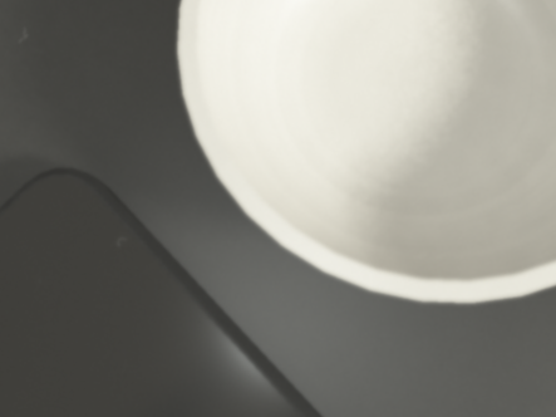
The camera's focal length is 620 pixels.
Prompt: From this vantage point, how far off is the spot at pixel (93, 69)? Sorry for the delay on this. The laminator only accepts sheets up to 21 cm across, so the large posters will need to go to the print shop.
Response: Roughly 12.2 cm.

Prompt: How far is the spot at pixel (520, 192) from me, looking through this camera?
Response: 10.9 cm or so.

